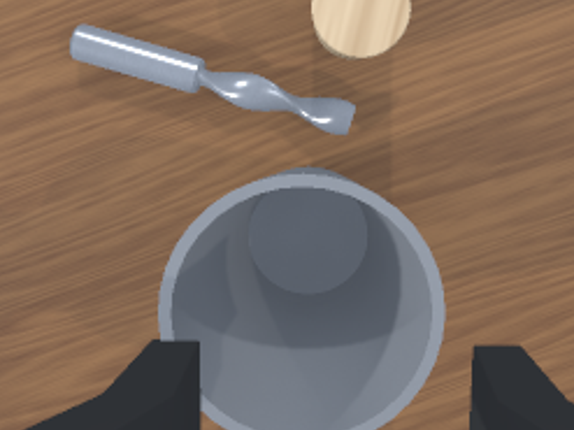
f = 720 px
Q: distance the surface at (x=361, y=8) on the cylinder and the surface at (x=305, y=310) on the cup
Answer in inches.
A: It's about 4 inches.
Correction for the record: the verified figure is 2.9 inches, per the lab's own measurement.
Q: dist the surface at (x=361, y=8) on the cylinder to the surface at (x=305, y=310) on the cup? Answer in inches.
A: Straight line: 2.9 inches.
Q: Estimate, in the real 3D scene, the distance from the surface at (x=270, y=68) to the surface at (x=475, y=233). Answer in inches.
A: 2.6 inches
